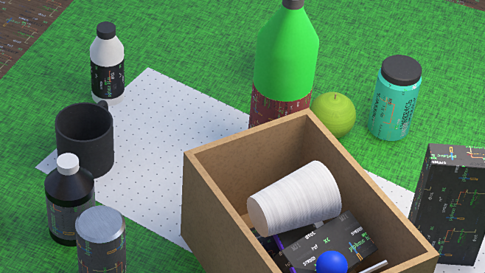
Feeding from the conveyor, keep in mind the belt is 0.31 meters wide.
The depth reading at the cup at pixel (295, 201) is 1.31 meters.
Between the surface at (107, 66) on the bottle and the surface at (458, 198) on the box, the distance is 0.59 meters.
